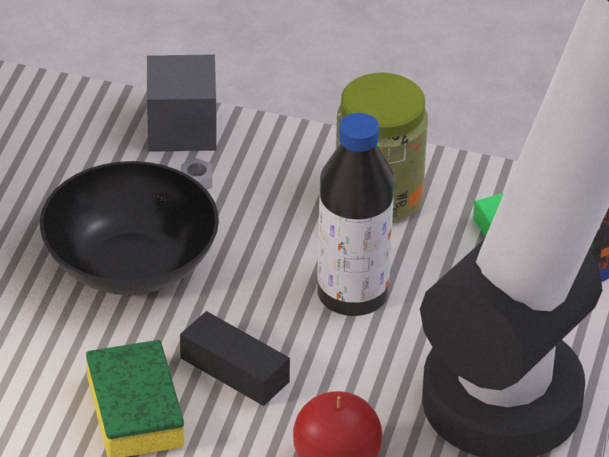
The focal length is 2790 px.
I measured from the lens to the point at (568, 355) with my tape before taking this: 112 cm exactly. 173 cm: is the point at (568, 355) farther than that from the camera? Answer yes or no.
no
